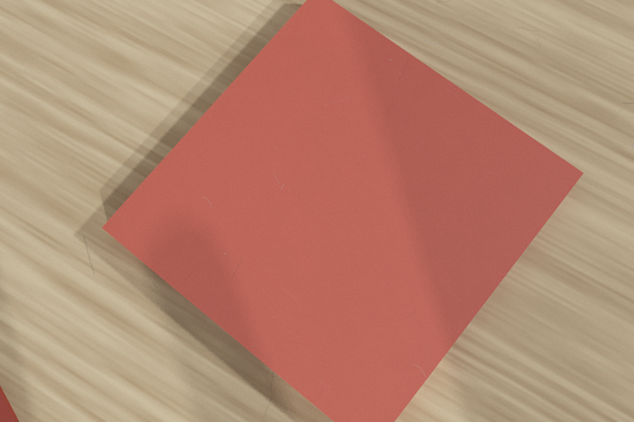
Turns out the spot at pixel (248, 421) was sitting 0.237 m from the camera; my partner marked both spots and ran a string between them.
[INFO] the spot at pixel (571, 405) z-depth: 0.234 m.
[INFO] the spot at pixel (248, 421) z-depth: 0.237 m.
